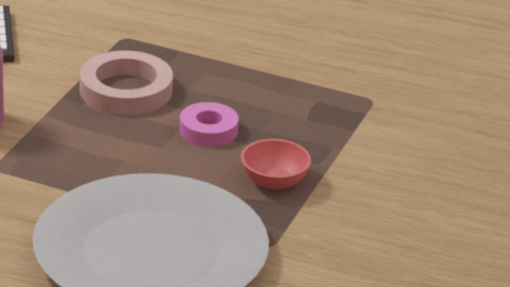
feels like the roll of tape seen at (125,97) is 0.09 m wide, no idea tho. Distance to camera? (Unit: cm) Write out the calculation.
True span ≈ 11.2 cm
Edges: (80, 82), (171, 82)
Span in pixels = 171 − 80 = 91 px
Focal length ≈ 1840 px
Depth = focal length × true span / span in pixels = 1840 × 11.2 / 91 = 226.5 cm
